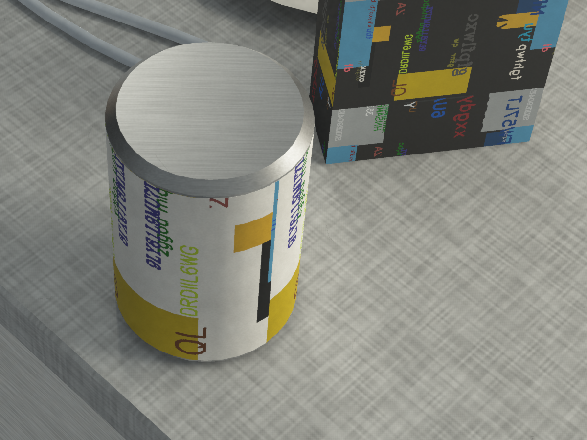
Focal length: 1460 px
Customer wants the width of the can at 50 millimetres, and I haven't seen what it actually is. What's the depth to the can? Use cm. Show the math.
True size ≈ 7.2 cm
Opposite edges: (110, 207), (306, 196)
Size in pixels = √((306 - 110)² + (207 - 196)²) = 196 px
Distance = focal length · true size / size in pixels = 1460 · 7.2 / 196 = 53.6 cm
